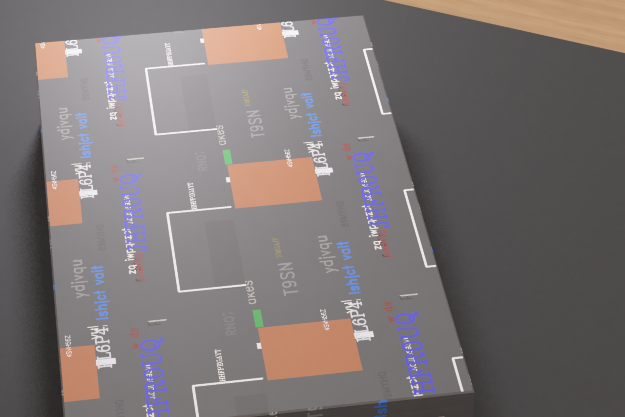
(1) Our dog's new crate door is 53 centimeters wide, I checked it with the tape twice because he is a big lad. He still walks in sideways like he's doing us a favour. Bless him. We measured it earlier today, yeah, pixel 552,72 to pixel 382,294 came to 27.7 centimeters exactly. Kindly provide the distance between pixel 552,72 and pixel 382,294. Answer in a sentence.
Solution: The answer is 27.7 centimeters.
